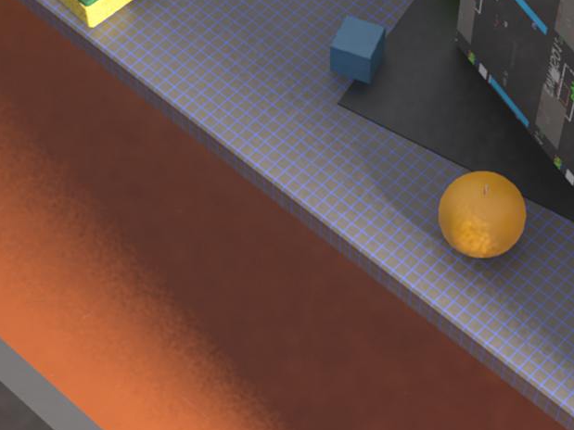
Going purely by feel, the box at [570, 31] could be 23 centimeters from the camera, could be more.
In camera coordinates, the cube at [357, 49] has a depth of 125 centimeters.
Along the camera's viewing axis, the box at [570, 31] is 111 centimeters out.
